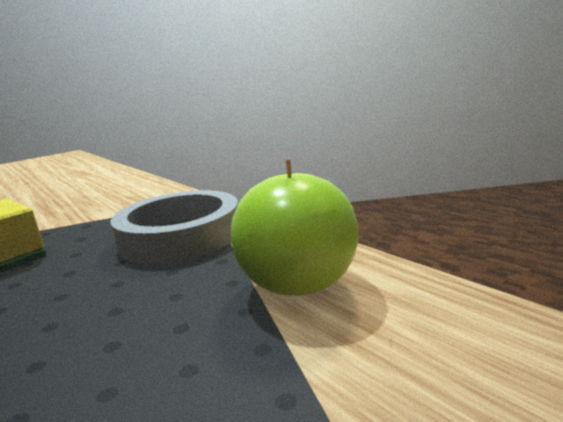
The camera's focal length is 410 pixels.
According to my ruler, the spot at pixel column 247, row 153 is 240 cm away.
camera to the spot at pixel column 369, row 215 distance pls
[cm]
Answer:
That's 229.2 cm.
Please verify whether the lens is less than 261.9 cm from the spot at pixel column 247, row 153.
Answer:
Yes
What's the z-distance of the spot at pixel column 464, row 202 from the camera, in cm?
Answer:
235.2 cm from the camera.
